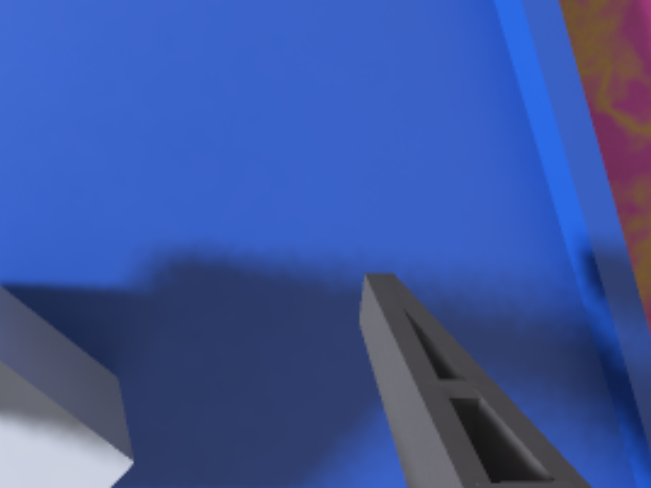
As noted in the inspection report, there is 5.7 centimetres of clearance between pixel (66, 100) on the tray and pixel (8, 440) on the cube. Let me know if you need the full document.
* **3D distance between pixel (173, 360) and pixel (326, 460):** 3.8 centimetres
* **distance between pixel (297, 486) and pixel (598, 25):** 10.6 centimetres
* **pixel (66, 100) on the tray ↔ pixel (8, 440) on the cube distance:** 5.7 centimetres
